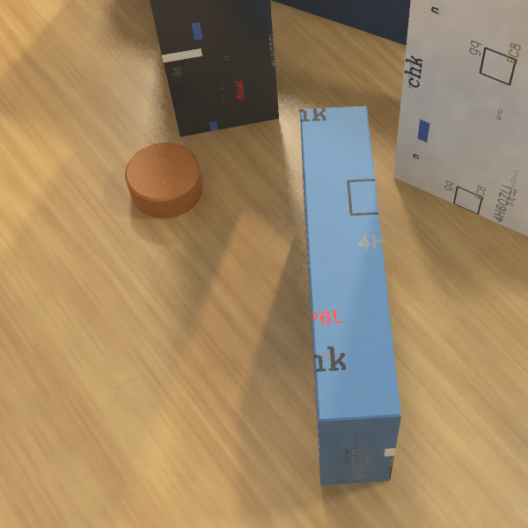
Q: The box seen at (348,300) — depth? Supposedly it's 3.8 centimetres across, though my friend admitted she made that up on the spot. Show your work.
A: True span ≈ 3.5 cm
Opposite edges: (310, 297), (386, 292)
Span in pixels = √((386 - 310)² + (297 - 292)²) = 76 px
Focal length ≈ 890 px
Distance from the camera = focal length · true span / span in pixels = 890 · 3.5 / 76 = 41.0 cm
